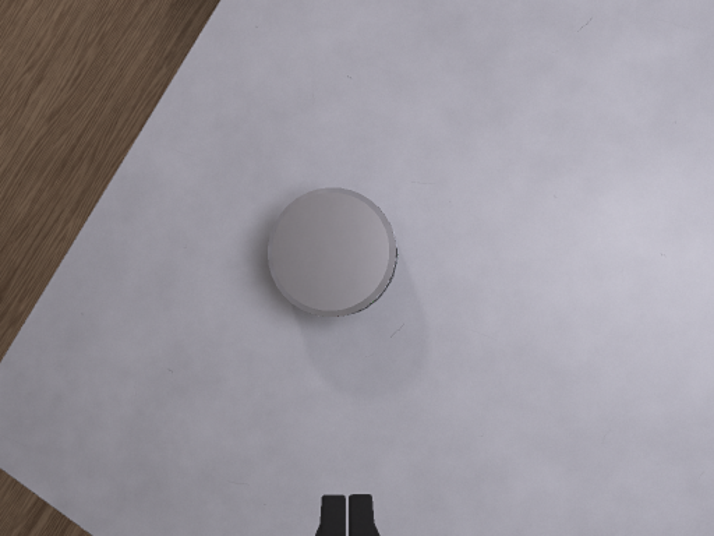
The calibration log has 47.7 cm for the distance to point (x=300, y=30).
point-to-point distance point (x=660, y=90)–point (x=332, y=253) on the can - 26.9 cm
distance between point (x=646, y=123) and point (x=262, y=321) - 32.2 cm
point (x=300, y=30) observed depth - 47.7 cm
